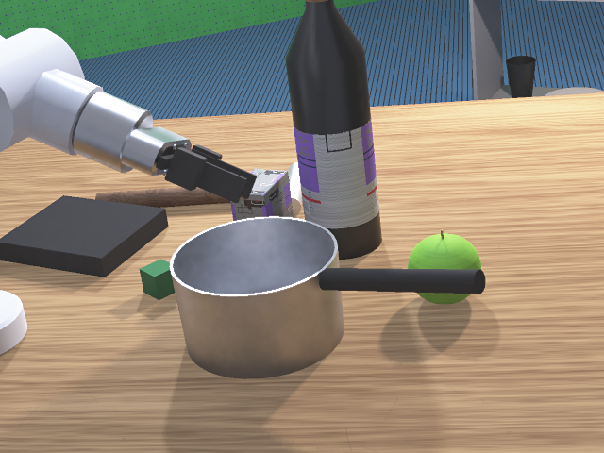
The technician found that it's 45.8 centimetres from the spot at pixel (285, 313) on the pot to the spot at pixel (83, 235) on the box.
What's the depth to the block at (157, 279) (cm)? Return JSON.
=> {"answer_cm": 149.8}
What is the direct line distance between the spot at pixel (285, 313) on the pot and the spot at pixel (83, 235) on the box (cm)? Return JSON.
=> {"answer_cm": 45.8}
